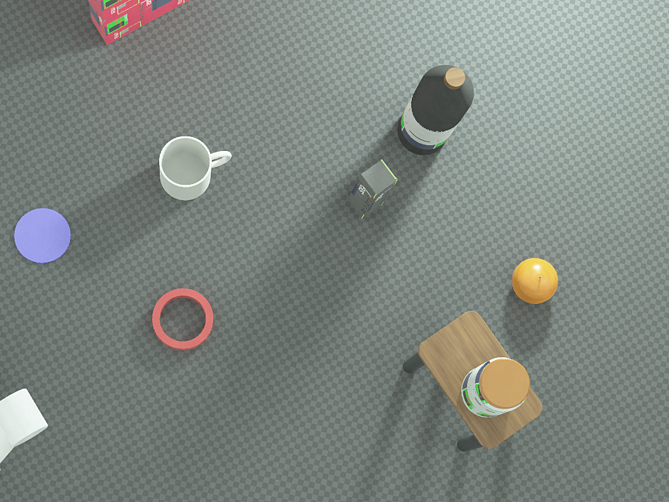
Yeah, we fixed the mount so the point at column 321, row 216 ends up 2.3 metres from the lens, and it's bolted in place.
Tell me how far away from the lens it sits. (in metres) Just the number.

2.3

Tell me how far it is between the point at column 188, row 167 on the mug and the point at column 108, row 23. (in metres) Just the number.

0.25

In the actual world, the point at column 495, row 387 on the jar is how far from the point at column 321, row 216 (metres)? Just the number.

0.46

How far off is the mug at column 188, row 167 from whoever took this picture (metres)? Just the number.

2.29

